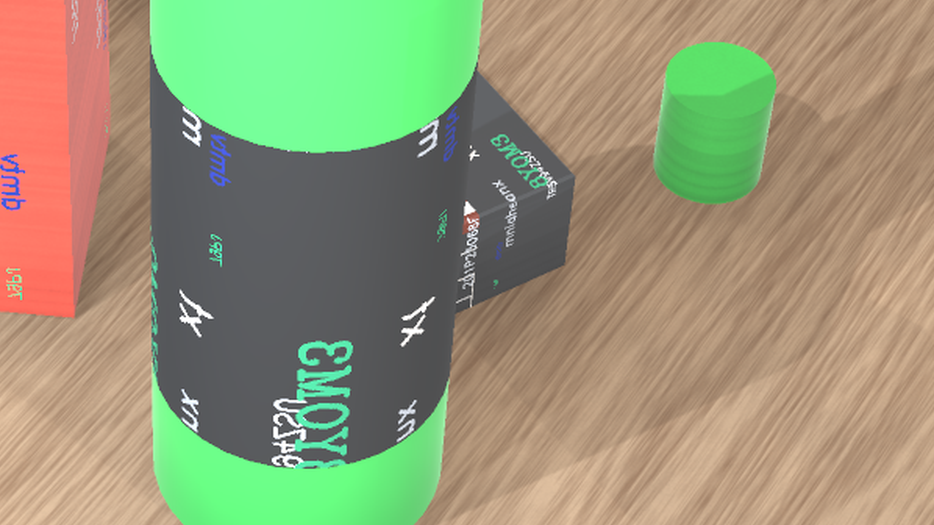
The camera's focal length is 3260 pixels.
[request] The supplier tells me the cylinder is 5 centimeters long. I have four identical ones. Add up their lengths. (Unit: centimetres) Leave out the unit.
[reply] 20
